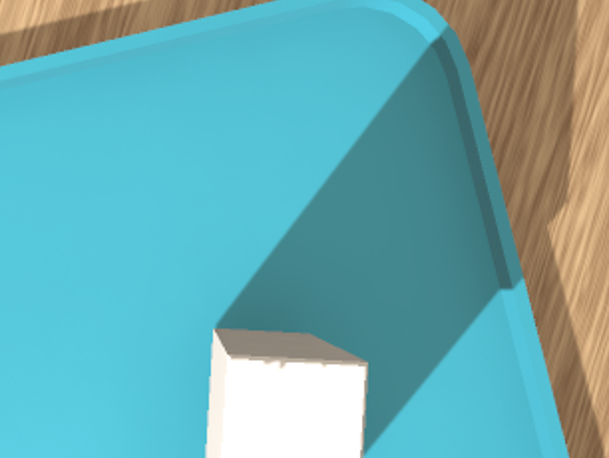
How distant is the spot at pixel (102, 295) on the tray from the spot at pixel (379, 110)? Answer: Around 10.7 centimetres
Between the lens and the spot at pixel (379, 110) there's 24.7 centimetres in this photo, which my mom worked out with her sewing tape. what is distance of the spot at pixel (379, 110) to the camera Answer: 24.7 centimetres
